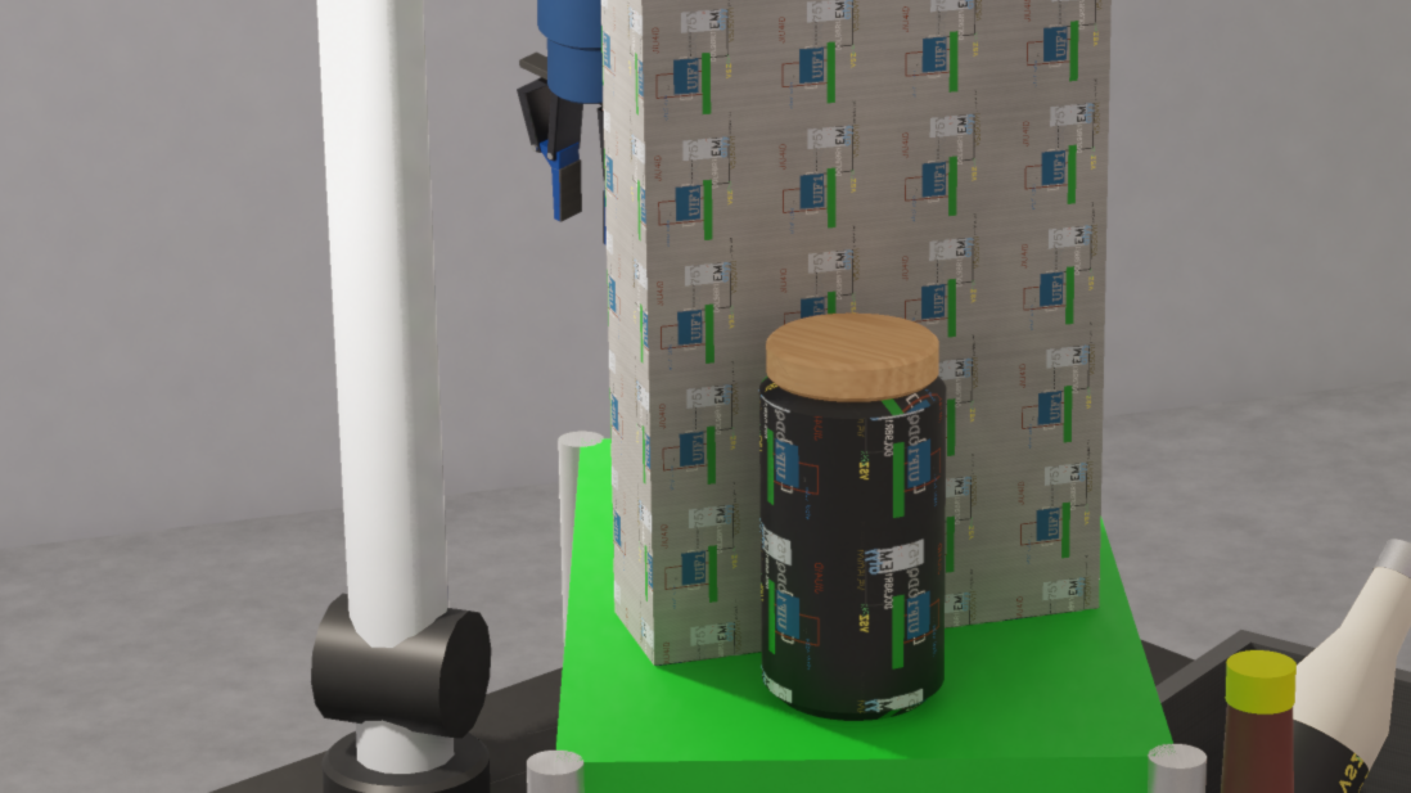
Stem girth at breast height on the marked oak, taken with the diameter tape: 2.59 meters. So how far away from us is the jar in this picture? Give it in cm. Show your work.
Real size ≈ 7.0 cm
Endpoints: (761, 517), (945, 517)
Size in the image = 945 - 761 = 184 px
Focal length ≈ 3520 px
Distance = focal length · real size / size in the image = 3520 · 7.0 / 184 = 133.9 cm
